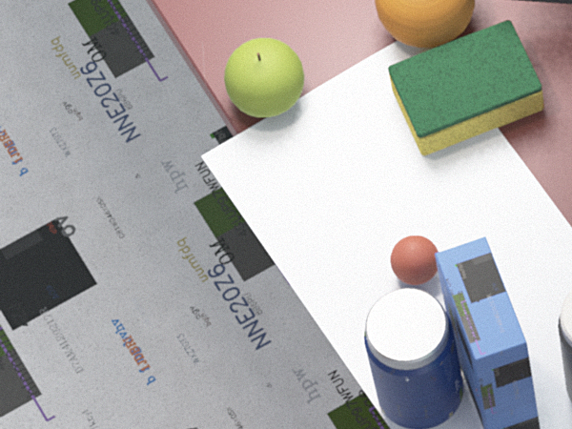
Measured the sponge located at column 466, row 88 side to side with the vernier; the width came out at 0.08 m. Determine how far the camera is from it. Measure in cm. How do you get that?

Real size = 8.0 cm (given)
Endpoints: (449, 43), (483, 131)
Apparent size = √((483 - 449)² + (131 - 43)²) = 94 px
Focal length ≈ 3960 px
Distance = focal length · real size / apparent size = 3960 · 8.0 / 94 = 337.0 cm
